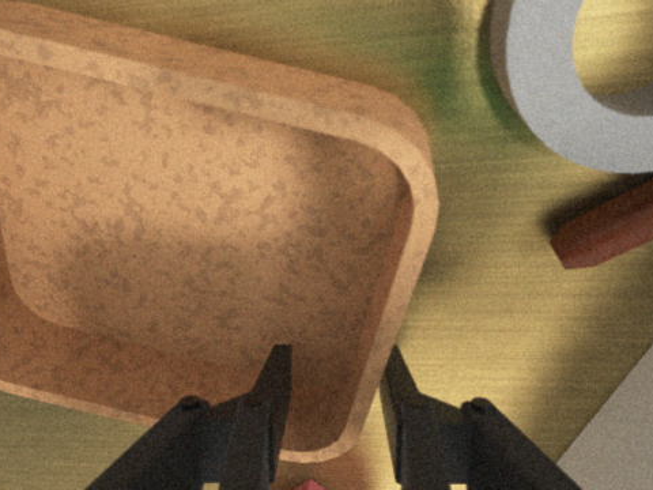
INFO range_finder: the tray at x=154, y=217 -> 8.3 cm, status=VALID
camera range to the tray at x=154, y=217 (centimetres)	8.3
